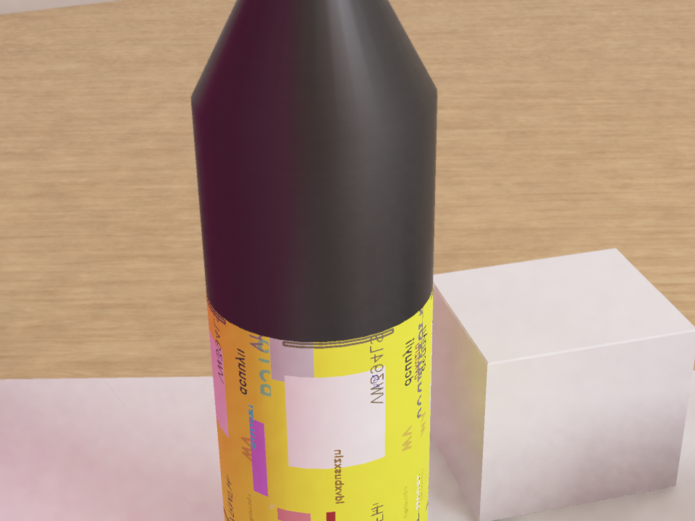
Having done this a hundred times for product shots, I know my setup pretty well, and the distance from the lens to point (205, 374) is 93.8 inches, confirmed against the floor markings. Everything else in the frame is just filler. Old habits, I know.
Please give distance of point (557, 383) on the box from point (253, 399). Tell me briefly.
The straight-line distance between point (557, 383) on the box and point (253, 399) is 8.6 inches.
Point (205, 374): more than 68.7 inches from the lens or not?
yes
